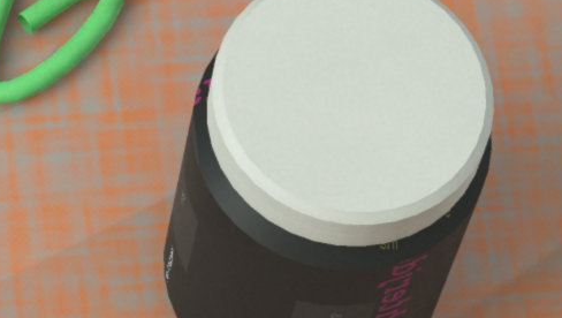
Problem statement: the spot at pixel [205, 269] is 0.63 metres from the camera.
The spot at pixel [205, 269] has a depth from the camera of 0.63 metres.
